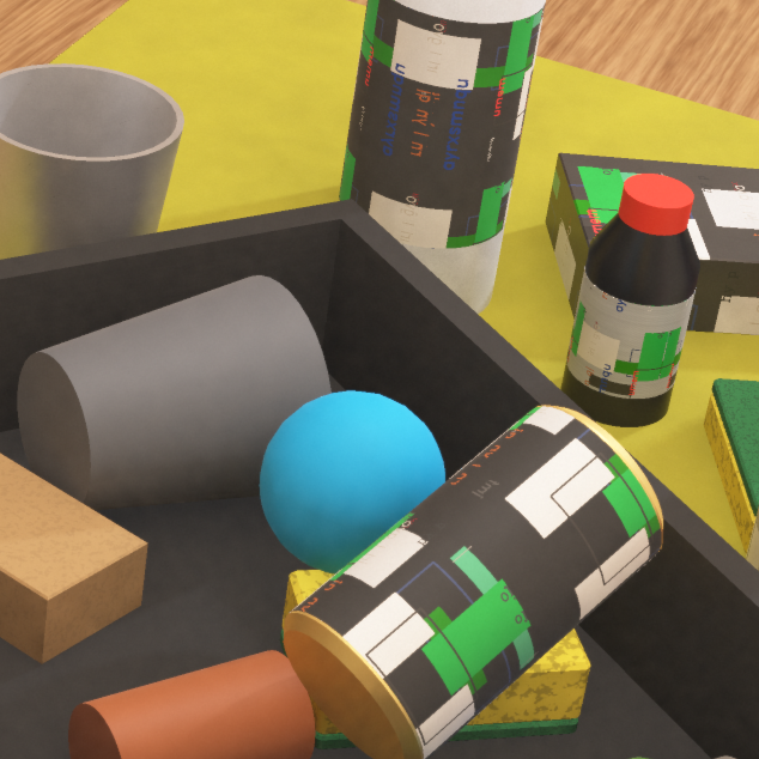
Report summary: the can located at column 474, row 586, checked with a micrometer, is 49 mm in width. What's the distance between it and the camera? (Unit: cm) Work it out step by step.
Real size ≈ 4.9 cm (given)
Edges: (412, 511), (541, 656)
Apparent size = √((541 − 412)² + (656 − 511)²) = 194 px
Focal length ≈ 2660 px
Depth = focal length × real size ÷ apparent size = 2660 × 4.9 ÷ 194 = 67.2 cm
